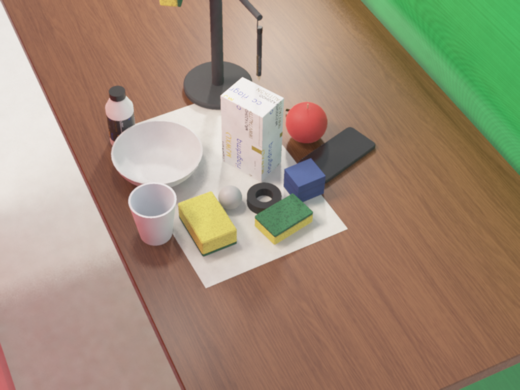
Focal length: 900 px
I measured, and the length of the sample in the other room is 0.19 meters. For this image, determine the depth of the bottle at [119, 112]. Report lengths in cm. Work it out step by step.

True size ≈ 8.8 cm
Edge pixels: (115, 85), (122, 132)
Apparent size = √((122 - 115)² + (132 - 85)²) = 48 px
Distance = focal length · true size / apparent size = 900 · 8.8 / 48 = 165.0 cm
